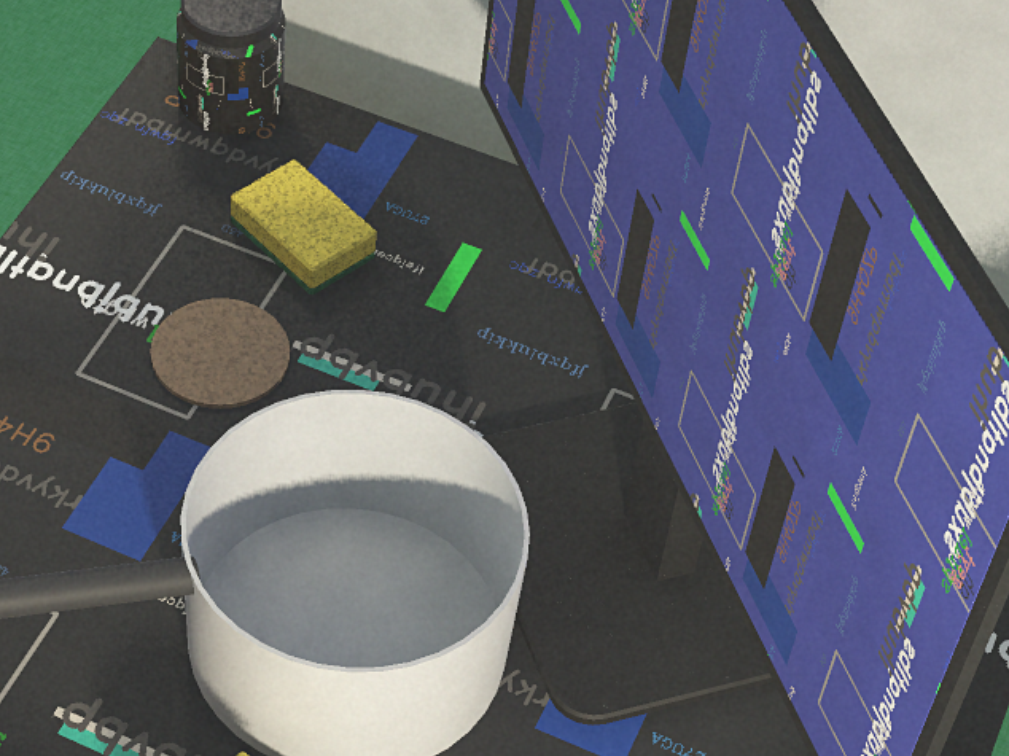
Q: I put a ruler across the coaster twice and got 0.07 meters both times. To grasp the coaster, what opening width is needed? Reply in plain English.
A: The width of the coaster is 0.07 meters.
